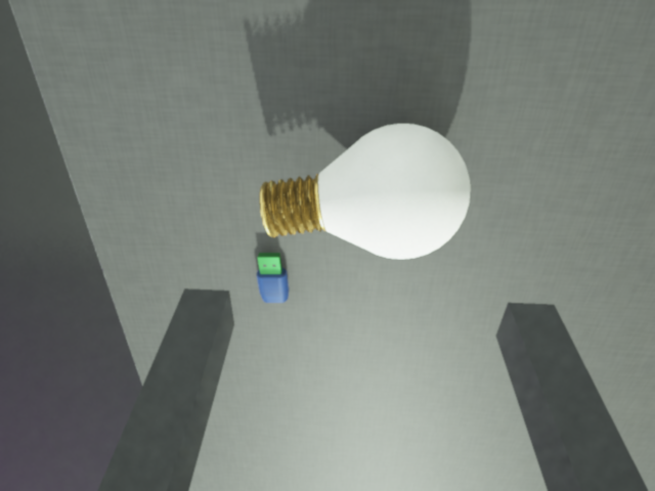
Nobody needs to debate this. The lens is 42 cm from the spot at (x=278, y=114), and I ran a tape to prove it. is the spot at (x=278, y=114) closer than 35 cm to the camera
No.
